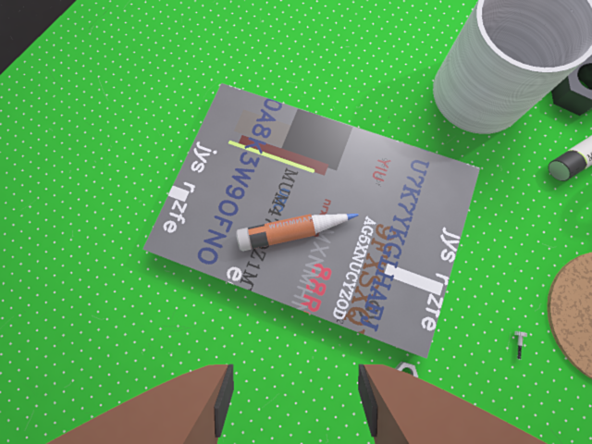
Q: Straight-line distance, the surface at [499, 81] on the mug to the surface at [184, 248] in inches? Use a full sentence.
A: In the real scene, the surface at [499, 81] on the mug and the surface at [184, 248] are separated by 9.4 inches, point to point.
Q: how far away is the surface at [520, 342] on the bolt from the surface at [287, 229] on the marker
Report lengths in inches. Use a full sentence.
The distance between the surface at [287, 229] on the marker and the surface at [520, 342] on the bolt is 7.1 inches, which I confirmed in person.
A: Measured point to point, the surface at [287, 229] on the marker and the surface at [520, 342] on the bolt are 7.1 inches apart.
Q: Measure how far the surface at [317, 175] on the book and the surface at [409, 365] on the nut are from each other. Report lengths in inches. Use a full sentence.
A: The 3D distance between the surface at [317, 175] on the book and the surface at [409, 365] on the nut comes to 5.9 inches.
